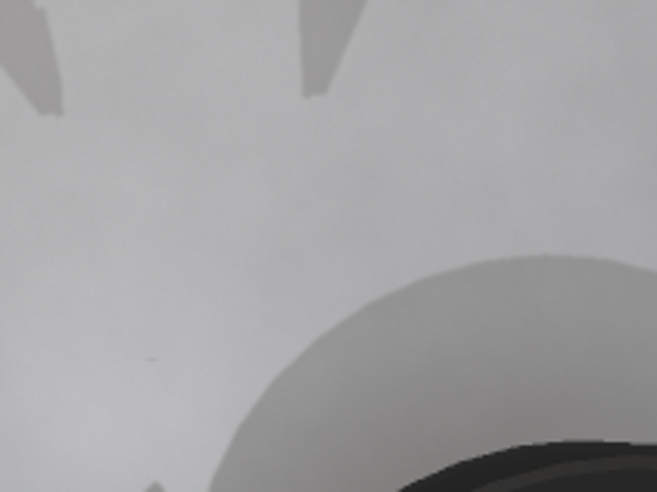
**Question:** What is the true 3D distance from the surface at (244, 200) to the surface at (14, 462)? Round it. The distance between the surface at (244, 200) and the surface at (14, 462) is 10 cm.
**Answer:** 10 cm

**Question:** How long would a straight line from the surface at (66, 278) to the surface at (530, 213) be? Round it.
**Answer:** 13 cm

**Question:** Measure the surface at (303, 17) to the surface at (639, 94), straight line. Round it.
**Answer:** 10 cm

